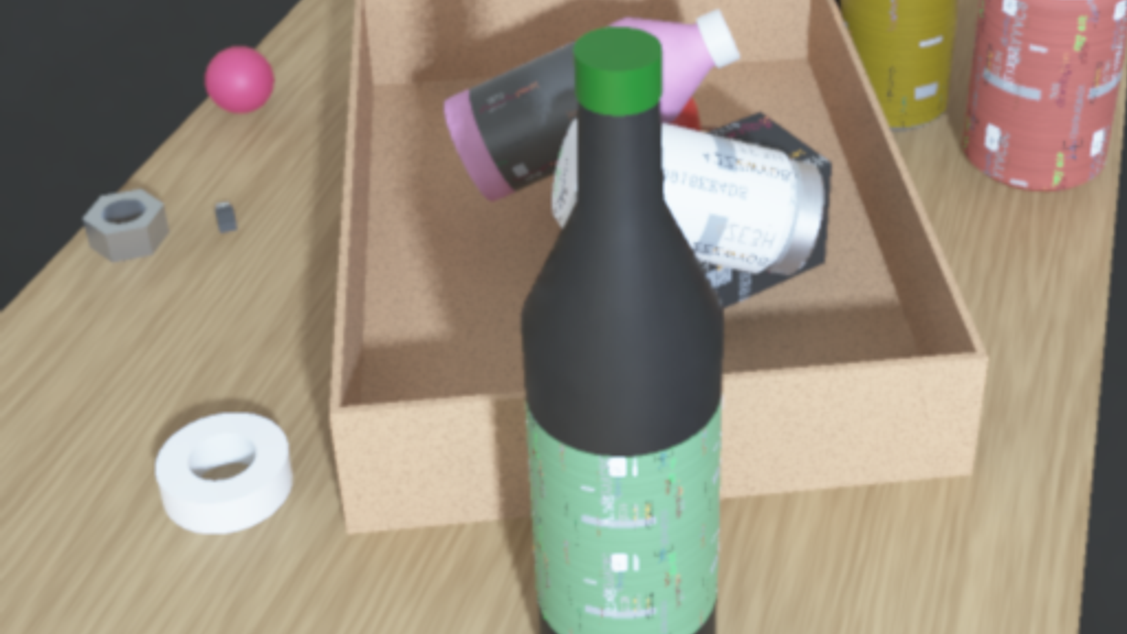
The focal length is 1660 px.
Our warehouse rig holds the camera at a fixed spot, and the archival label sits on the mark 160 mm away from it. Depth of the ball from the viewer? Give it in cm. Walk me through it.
True size: about 4.1 cm
Edge pixels: (209, 95), (269, 65)
Size in the image = sqrt((269 - 209)^2 + (95 - 65)^2) = 67 px
Distance from the camera = focal length * true size / size in the image = 1660 * 4.1 / 67 = 101.6 cm
